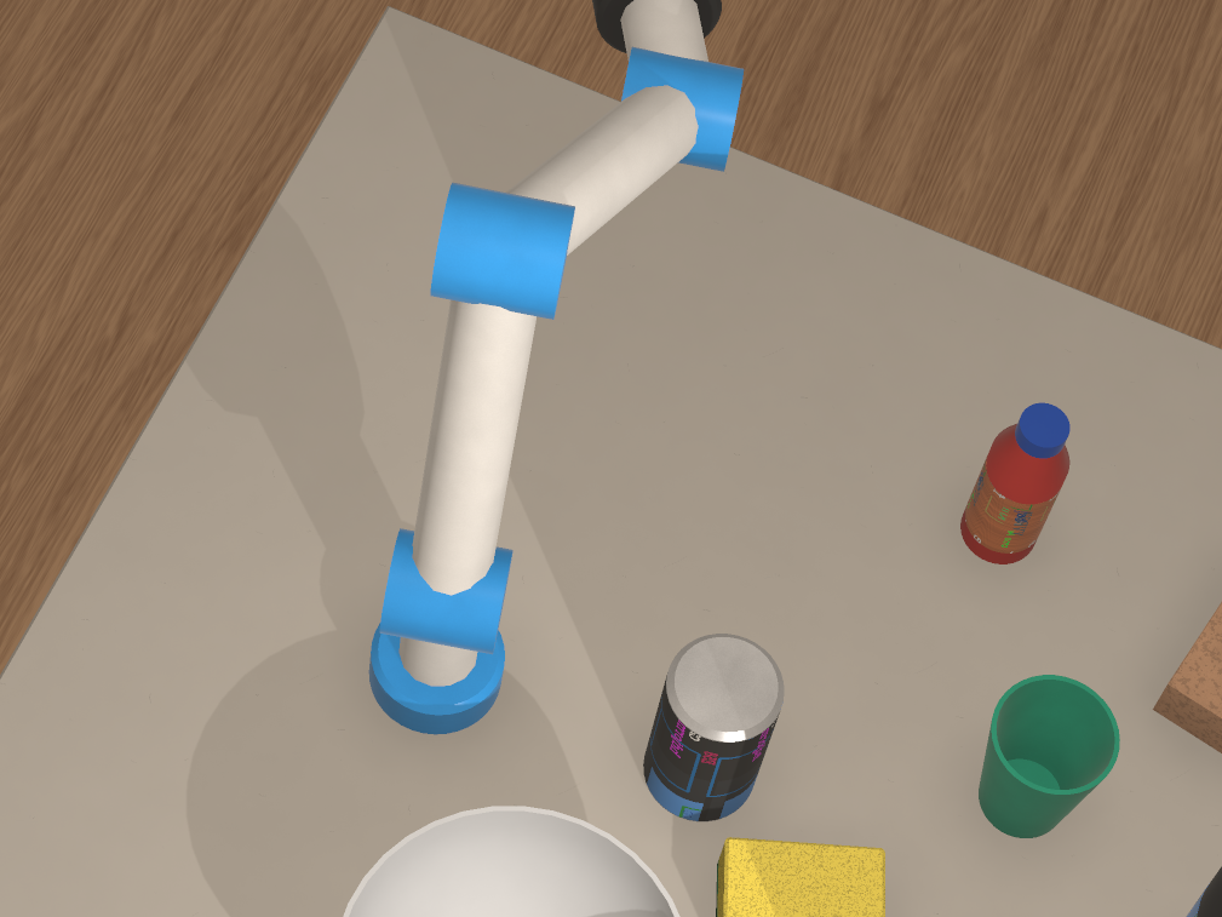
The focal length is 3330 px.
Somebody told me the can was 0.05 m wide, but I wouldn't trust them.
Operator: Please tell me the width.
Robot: 0.06 m.
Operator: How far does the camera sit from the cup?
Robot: 1.96 m.
